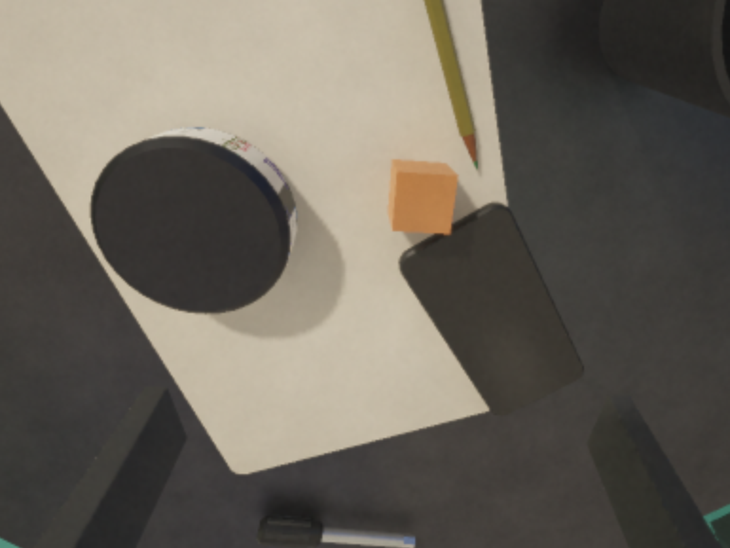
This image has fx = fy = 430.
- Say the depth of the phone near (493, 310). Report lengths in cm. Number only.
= 25.2
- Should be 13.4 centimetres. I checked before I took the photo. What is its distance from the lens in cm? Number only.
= 13.4
